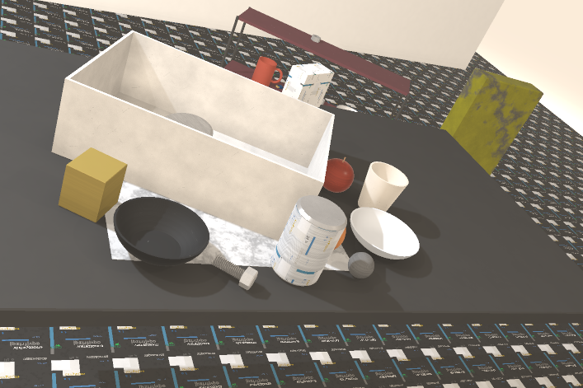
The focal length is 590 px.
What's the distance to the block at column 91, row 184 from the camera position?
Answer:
~29.6 inches
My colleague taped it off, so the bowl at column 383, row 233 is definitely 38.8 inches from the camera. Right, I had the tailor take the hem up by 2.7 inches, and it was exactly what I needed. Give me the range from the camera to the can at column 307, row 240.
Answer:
~29.6 inches
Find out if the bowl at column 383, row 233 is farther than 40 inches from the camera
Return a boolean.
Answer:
false
